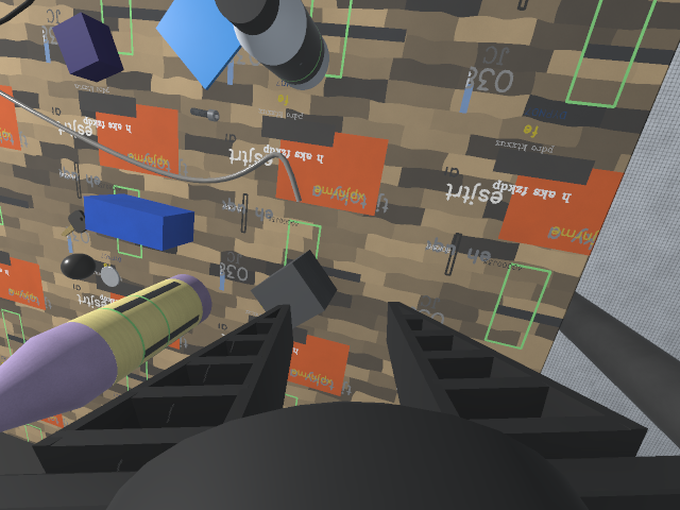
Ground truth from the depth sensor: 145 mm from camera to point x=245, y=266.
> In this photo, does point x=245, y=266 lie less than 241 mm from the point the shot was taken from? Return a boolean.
true
